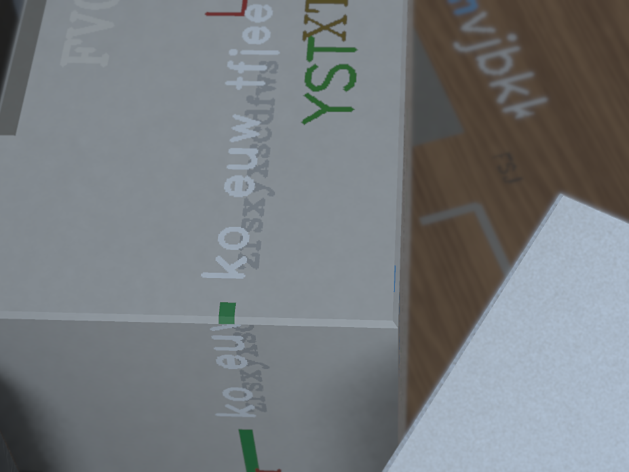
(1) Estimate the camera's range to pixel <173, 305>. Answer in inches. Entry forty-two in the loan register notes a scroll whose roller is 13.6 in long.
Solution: 8.3 in
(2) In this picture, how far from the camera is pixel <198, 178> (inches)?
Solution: 8.8 in
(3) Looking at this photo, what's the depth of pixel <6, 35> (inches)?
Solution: 17.9 in
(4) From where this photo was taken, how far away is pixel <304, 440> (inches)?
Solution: 9.3 in
